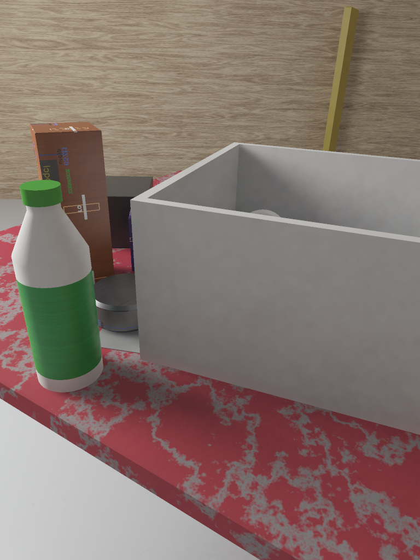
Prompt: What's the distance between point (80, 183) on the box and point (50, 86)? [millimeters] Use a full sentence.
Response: A string stretched from point (80, 183) on the box to point (50, 86) would measure 2714 mm.

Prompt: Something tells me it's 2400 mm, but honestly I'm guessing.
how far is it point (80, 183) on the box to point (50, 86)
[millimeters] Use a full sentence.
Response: The direct distance between point (80, 183) on the box and point (50, 86) works out to 2714 mm.

